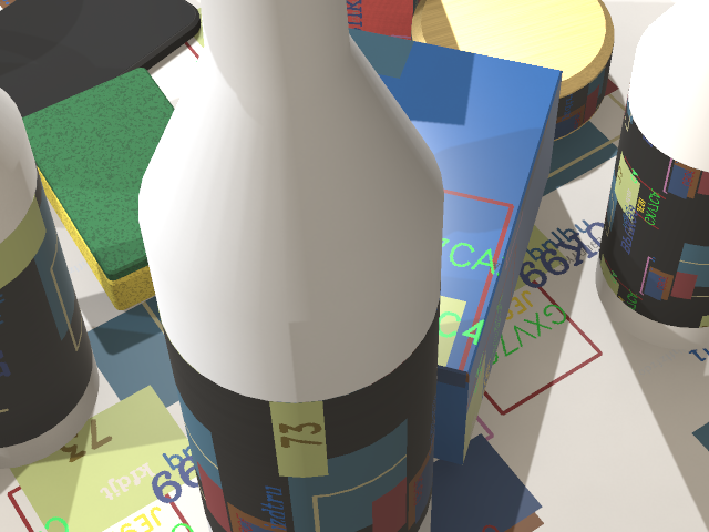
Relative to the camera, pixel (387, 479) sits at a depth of 418 mm.
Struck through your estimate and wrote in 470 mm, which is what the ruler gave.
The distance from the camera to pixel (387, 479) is 470 mm.
